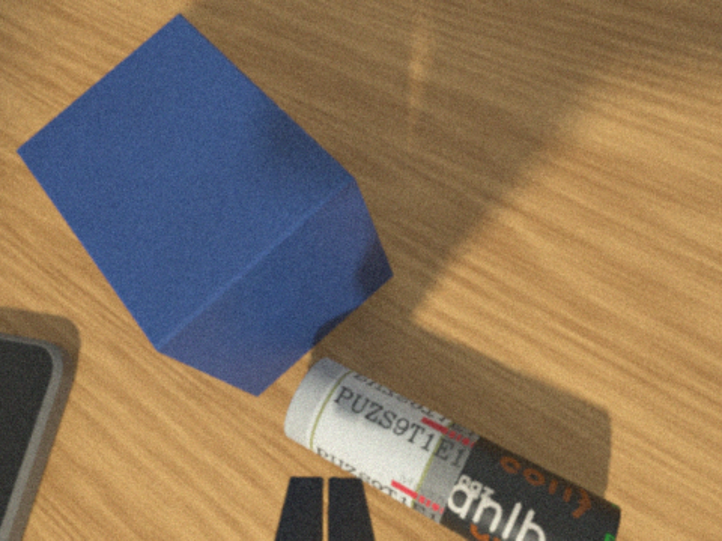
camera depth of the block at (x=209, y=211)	11.7 centimeters
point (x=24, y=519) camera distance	15.9 centimeters
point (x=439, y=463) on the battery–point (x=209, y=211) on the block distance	6.9 centimeters
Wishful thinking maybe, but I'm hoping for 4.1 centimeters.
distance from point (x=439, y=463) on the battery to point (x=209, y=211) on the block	6.9 centimeters
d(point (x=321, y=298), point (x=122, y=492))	7.7 centimeters
